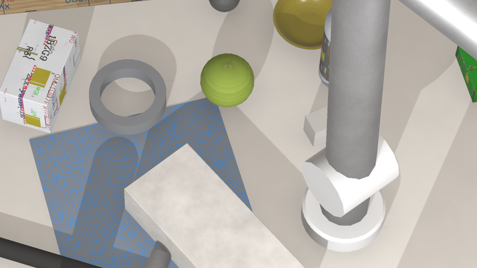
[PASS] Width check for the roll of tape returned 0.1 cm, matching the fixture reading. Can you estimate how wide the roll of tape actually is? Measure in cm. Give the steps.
0.1 cm can't be right, so I'll go by the picture.
Depth ≈ 256.7 cm
Edge pixels: (89, 97), (166, 97)
Size in the image = 166 - 89 = 77 px
Focal length ≈ 1890 px
True size = depth * size in the image / focal length = 256.7 * 77 / 1890 = 10.5 cm
